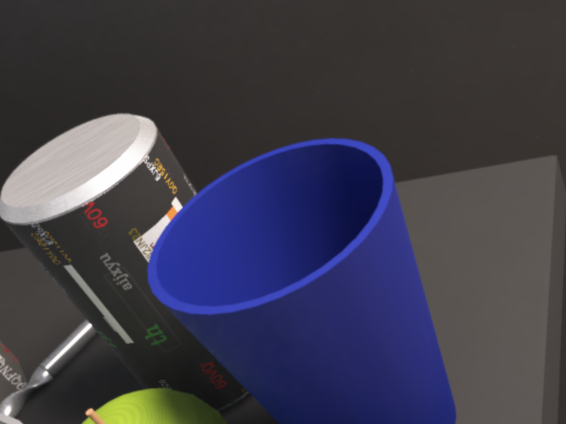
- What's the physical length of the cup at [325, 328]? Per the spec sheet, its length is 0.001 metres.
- That 0.001 metres doesn't fit this picture. I'd estimate 0.122 metres.
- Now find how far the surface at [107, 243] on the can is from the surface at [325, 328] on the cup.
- around 0.107 metres
